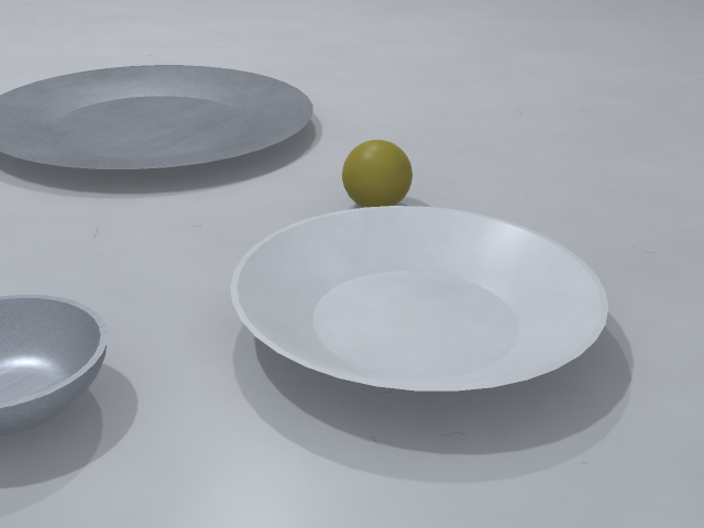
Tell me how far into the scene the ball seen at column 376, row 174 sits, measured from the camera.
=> about 51.3 cm
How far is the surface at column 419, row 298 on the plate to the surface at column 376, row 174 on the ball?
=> about 10.5 cm
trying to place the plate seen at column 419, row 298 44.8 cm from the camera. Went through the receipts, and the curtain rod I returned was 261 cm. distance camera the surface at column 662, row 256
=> about 49.2 cm
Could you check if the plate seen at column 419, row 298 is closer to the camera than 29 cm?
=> nope
